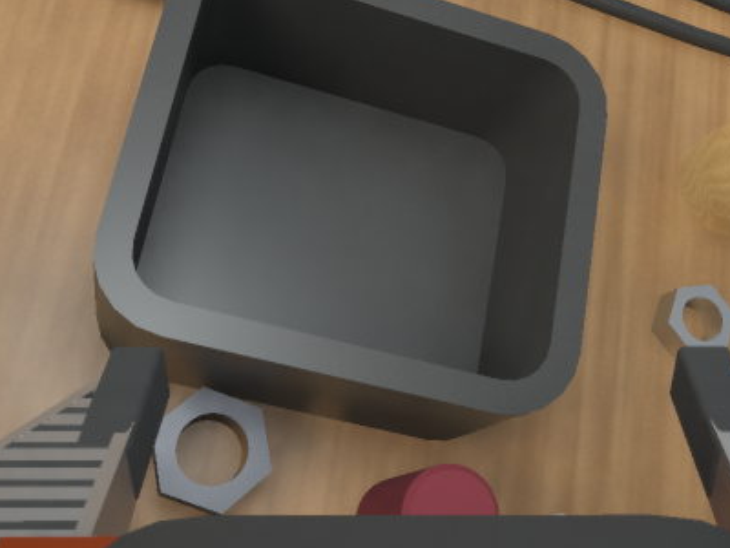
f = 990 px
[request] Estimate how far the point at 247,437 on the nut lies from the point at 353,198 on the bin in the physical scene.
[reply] 0.072 m
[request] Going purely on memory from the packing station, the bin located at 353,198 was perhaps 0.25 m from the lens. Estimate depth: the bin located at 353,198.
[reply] 0.27 m
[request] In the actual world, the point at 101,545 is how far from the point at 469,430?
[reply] 0.118 m
